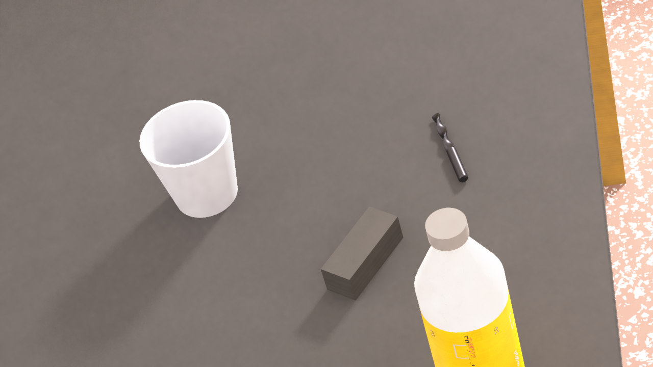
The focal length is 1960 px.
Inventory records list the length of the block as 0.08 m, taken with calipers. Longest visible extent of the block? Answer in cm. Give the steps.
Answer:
Real size = 8.0 cm (given)
So the length is 8.0 cm.
